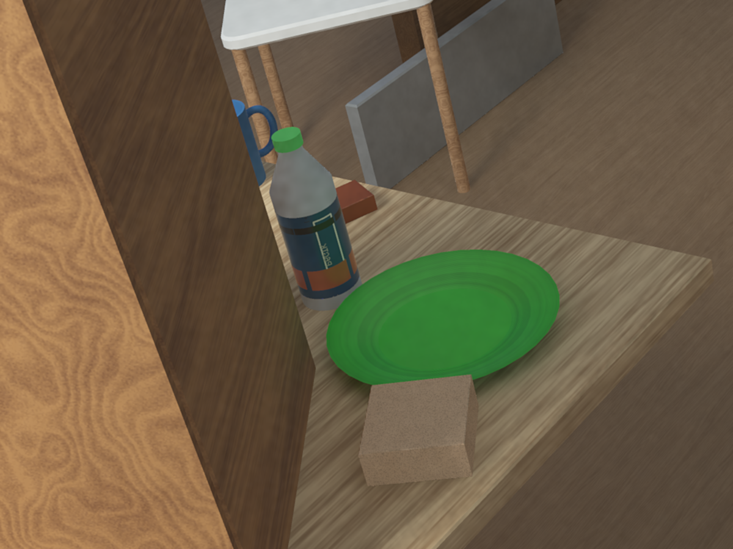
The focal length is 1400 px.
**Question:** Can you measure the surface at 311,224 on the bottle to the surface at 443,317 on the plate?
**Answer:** Around 16.3 centimeters.

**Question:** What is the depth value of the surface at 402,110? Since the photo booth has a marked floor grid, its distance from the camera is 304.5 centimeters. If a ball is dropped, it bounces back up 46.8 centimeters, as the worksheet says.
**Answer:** 304.5 centimeters.

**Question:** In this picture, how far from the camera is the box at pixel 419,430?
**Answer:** Around 121 centimeters.

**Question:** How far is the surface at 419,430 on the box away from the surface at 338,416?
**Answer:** Around 13 centimeters.

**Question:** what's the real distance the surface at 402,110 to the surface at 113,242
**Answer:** Around 218.5 centimeters.

